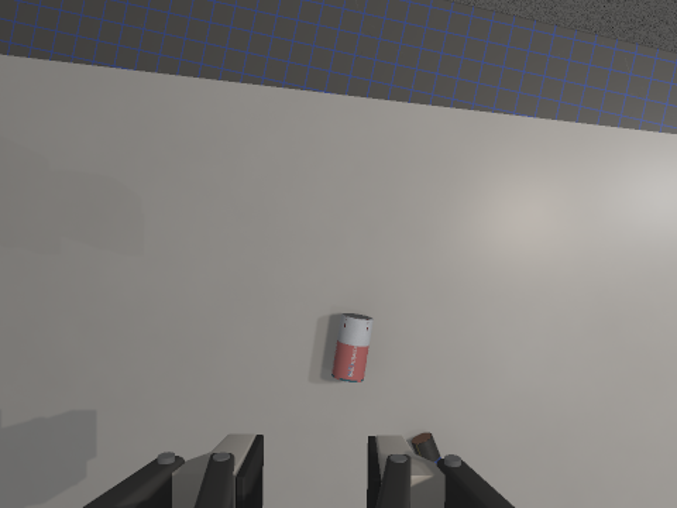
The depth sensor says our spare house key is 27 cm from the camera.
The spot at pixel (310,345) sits 41.1 cm from the camera.
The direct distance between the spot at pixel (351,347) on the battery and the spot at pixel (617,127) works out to 28 cm.
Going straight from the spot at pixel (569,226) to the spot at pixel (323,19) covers 26.3 cm.
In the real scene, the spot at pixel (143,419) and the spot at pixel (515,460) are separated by 31 cm, point to point.
